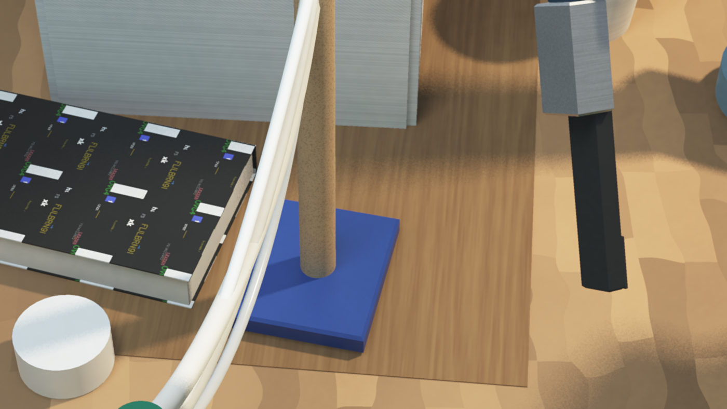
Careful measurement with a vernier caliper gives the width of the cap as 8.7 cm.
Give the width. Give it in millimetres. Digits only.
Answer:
87
